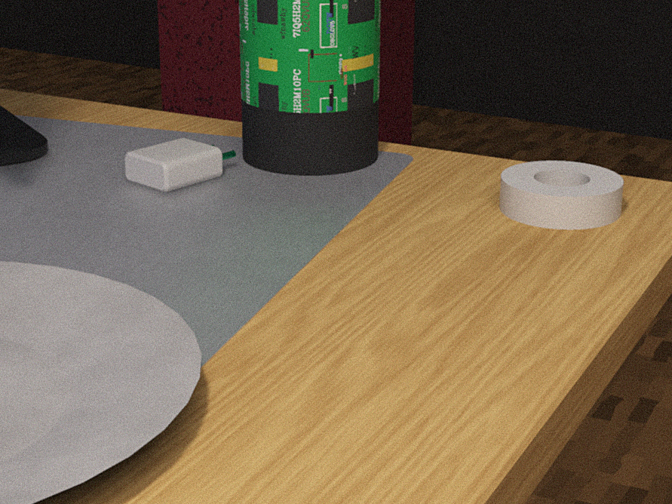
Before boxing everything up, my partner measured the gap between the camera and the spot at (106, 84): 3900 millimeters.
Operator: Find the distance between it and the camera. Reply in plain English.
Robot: The camera sees the spot at (106, 84) at a depth of 3900 millimeters.
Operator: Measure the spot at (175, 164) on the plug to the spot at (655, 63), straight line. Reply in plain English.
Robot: The Euclidean distance from the spot at (175, 164) on the plug to the spot at (655, 63) measures 2738 millimeters.
